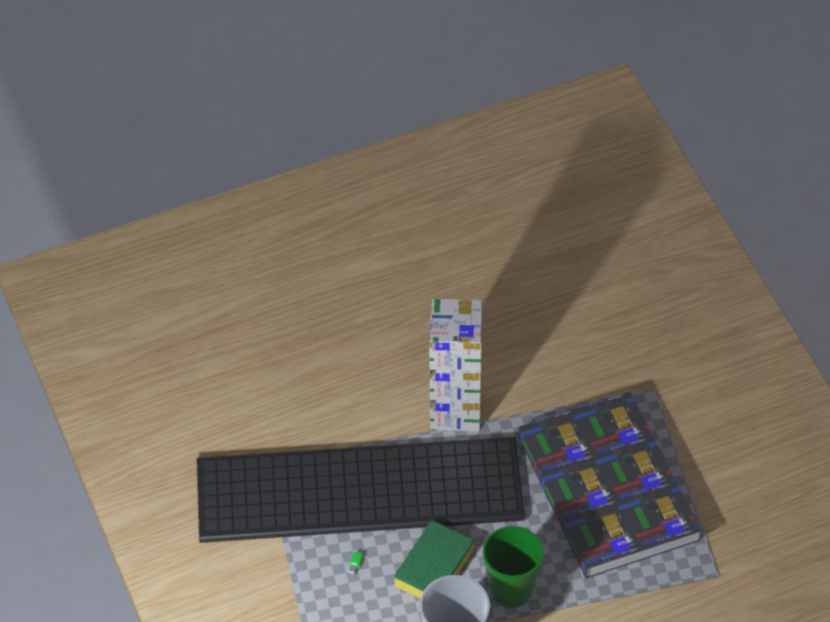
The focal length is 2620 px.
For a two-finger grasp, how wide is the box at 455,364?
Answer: ~7 cm.
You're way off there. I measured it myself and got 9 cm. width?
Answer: 9 cm.
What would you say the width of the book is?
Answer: ~23 cm.
